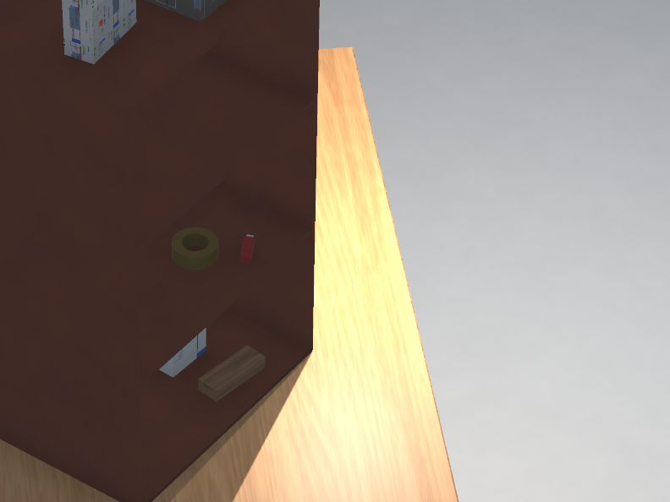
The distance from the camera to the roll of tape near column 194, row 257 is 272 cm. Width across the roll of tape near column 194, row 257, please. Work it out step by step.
Depth = 272.0 cm, as given
Edge pixels: (172, 248), (218, 248)
Size in pixels = 218 - 172 = 46 px
Focal length ≈ 2990 px
Real size = depth × size in pixels / focal length = 272.0 × 46 / 2990 = 4.2 cm
